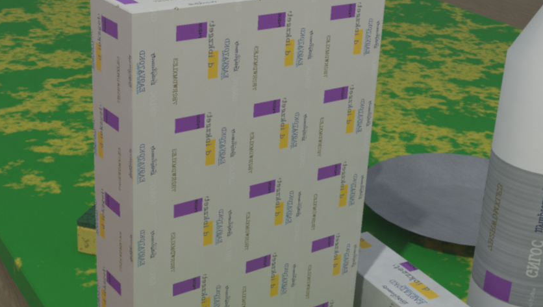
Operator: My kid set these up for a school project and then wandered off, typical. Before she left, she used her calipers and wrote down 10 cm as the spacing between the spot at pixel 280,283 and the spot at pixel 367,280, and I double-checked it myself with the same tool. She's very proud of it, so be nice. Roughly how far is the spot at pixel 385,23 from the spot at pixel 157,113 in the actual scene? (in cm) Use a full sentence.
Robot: The segment joining the spot at pixel 385,23 and the spot at pixel 157,113 has a length of 115.2 centimeters.
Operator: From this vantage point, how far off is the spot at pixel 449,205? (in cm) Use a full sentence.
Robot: The camera depth at the spot at pixel 449,205 is 95.9 centimeters.
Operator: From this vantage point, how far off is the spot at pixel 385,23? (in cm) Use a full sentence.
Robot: The camera depth at the spot at pixel 385,23 is 165.5 centimeters.
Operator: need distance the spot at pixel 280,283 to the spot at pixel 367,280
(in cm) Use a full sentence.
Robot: As the crow flies, the spot at pixel 280,283 to the spot at pixel 367,280 is 10 centimeters.
